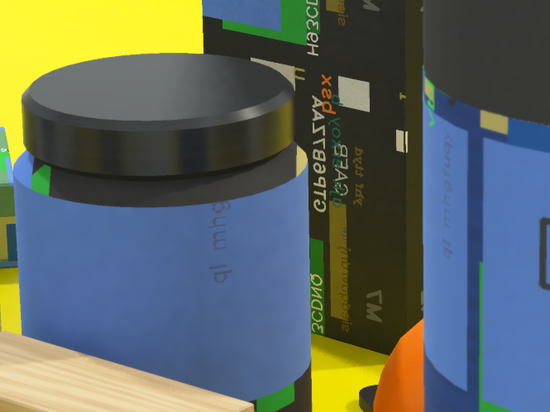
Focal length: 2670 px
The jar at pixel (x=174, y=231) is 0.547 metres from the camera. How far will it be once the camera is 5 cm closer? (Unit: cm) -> 49.7 cm
